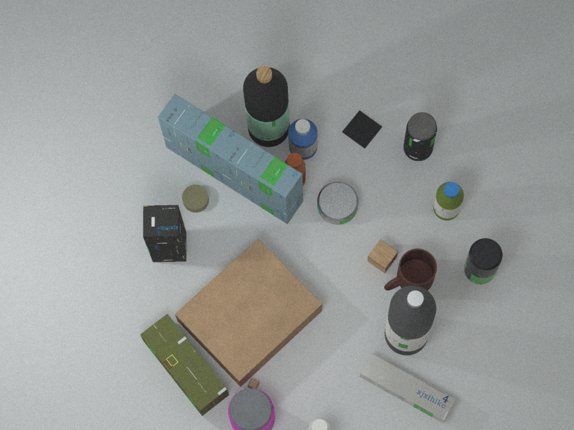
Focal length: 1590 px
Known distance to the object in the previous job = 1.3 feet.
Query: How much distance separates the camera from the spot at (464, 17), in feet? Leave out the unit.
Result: 11.2
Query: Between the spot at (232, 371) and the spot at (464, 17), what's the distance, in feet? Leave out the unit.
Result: 3
